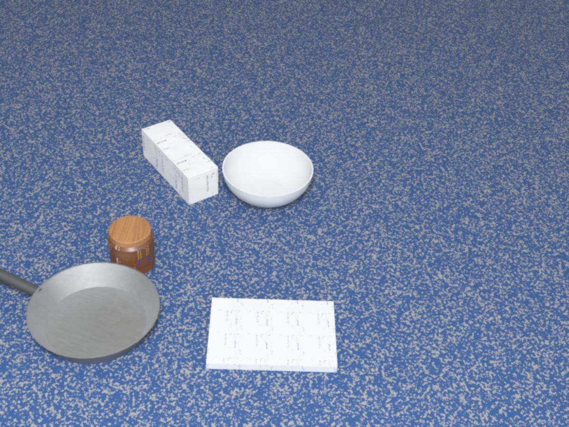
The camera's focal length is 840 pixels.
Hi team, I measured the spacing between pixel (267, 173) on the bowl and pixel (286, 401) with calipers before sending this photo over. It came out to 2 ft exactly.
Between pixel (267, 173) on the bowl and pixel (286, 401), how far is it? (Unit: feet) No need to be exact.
2 ft

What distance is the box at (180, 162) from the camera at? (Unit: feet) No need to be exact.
About 6 ft

